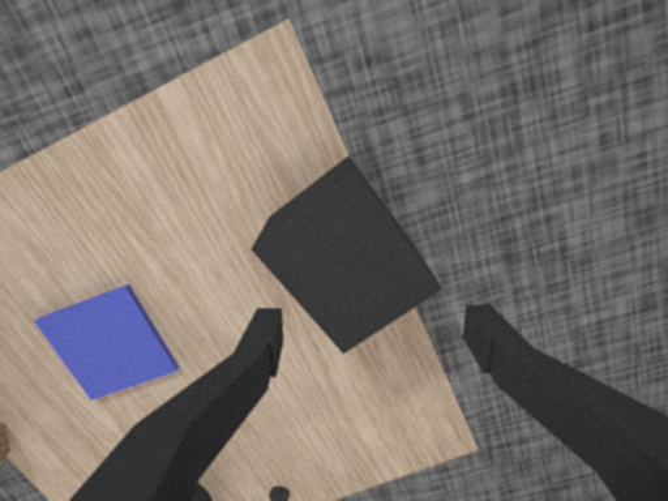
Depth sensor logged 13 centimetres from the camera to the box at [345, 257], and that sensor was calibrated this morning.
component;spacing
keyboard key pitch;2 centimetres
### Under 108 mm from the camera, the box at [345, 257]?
Nope

